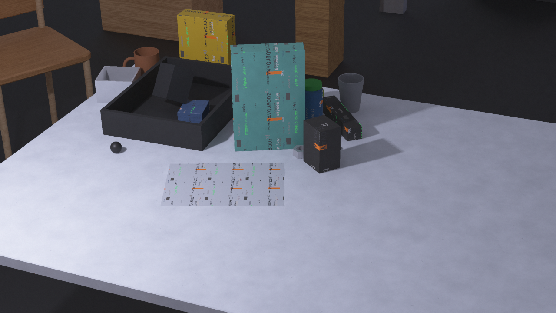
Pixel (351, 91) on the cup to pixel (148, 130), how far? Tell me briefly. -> Roughly 0.6 meters in a straight line.
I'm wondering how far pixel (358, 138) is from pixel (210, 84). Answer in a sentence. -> I'd say 0.6 meters.
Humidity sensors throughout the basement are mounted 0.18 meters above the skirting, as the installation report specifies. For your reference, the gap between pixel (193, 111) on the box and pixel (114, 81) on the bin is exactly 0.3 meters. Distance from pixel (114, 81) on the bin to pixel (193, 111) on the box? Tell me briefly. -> Using the given value, 0.3 meters.
